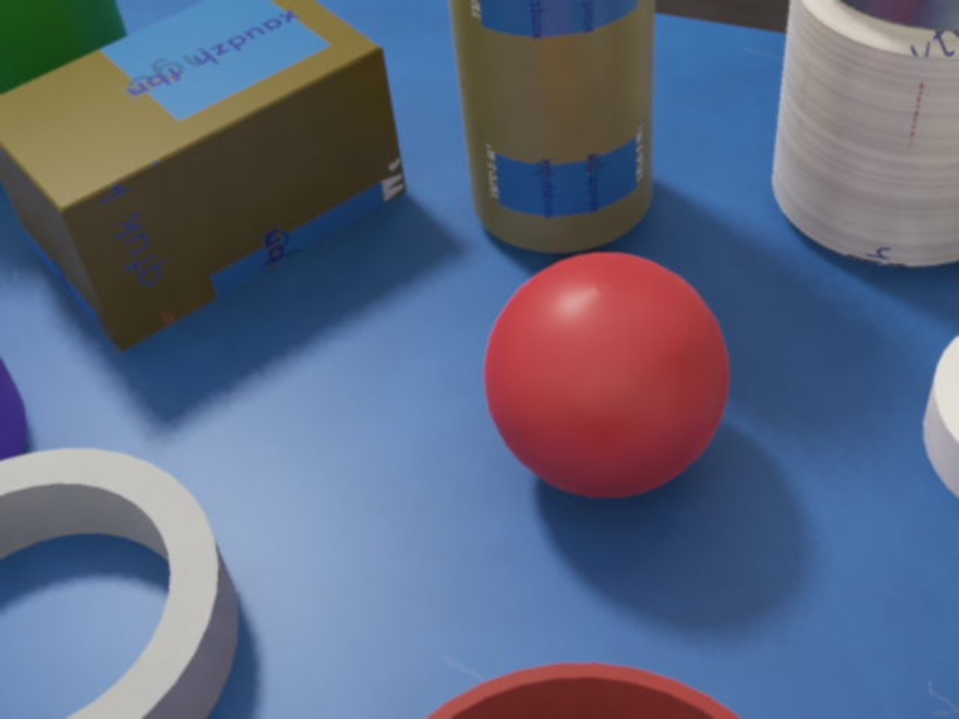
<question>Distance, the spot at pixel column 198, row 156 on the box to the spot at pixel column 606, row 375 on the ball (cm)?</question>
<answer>15.6cm.</answer>
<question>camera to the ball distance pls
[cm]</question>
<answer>32.1cm.</answer>
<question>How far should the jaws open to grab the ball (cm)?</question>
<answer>6.4cm.</answer>
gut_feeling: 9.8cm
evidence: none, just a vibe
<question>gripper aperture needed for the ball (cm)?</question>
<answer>6.4cm.</answer>
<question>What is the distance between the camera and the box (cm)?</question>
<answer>39.9cm.</answer>
